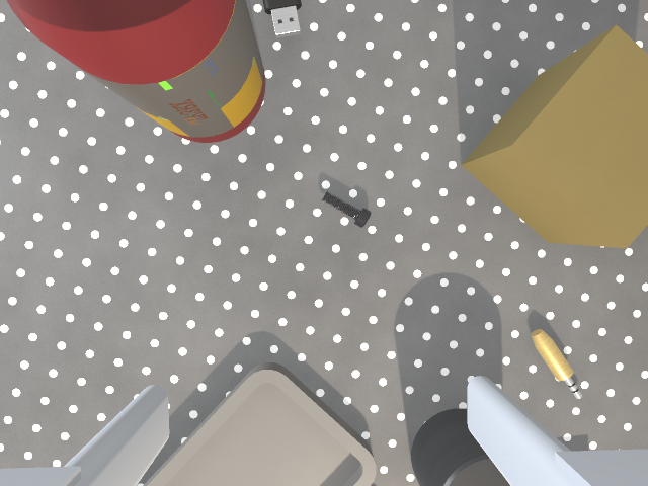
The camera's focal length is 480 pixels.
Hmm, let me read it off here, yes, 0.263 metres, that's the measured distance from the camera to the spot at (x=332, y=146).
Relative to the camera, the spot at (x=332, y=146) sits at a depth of 0.263 metres.
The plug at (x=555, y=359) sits 0.262 metres from the camera.
